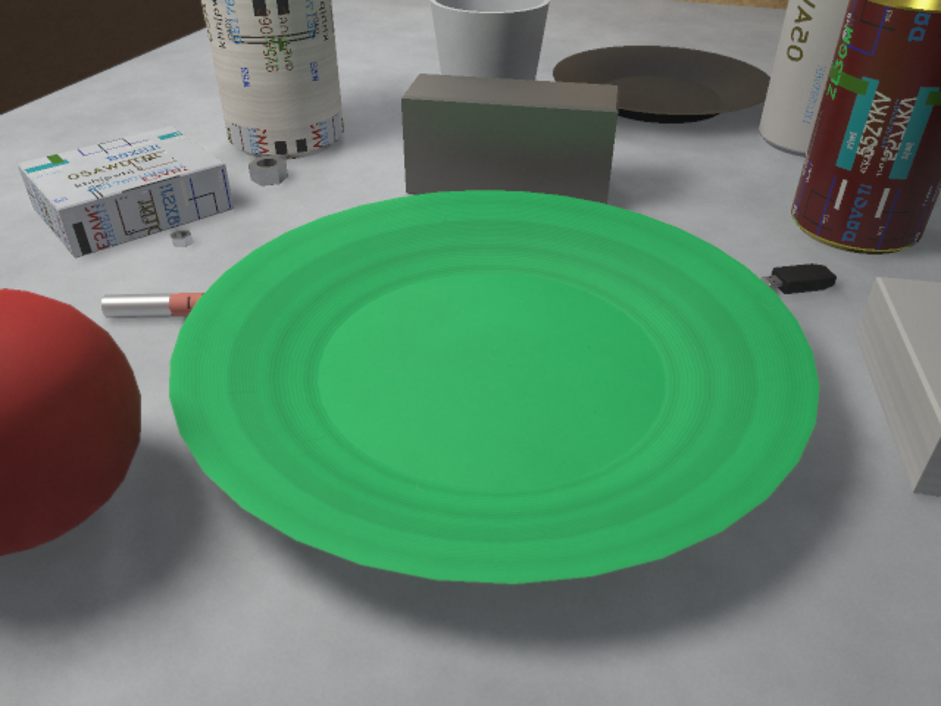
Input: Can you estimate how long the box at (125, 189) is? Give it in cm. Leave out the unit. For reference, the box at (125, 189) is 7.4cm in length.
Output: 7.4
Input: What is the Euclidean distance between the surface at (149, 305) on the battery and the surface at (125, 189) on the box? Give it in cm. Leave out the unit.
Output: 6.3
